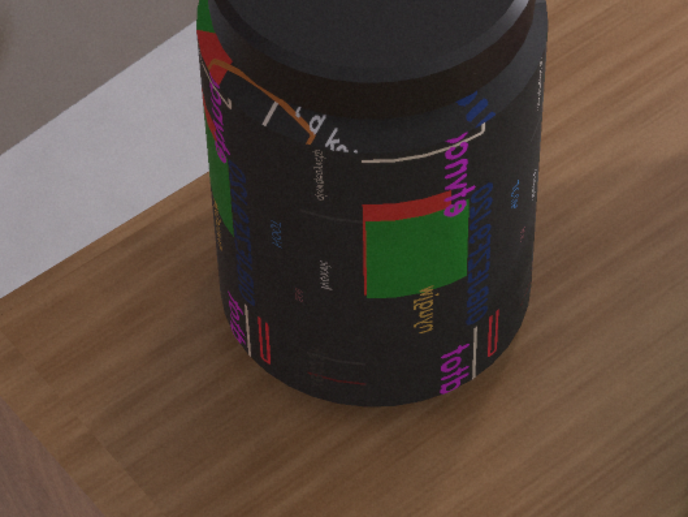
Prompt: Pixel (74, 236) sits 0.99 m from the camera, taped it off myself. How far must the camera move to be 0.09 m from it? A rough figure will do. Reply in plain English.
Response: Going by the figure you gave, it's 0.9 m.

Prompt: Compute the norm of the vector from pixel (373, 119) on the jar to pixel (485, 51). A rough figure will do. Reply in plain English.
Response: I get 0.02 m.

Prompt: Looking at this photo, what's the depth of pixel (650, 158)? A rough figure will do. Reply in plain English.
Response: The camera is 0.5 m from pixel (650, 158).

